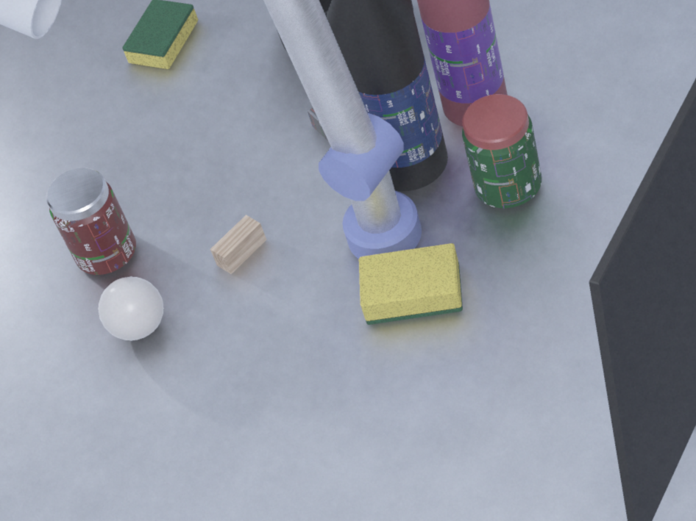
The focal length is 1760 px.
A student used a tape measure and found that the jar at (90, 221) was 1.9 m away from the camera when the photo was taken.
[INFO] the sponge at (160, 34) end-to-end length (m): 0.1
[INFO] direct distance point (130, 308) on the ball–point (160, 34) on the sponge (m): 0.5
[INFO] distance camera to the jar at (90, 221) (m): 1.9
